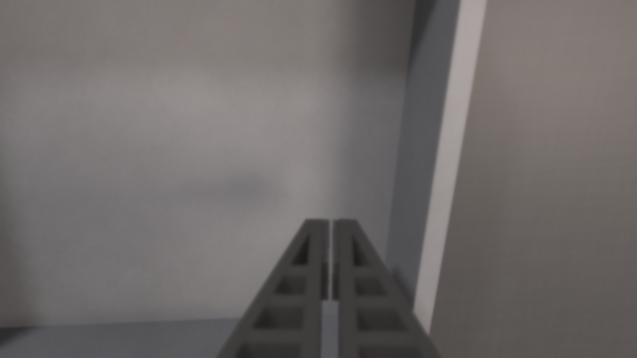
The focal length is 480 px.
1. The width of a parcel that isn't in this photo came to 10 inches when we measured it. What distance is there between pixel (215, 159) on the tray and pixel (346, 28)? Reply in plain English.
2 inches or so.
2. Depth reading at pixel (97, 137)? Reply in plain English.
Approximately 5 inches.
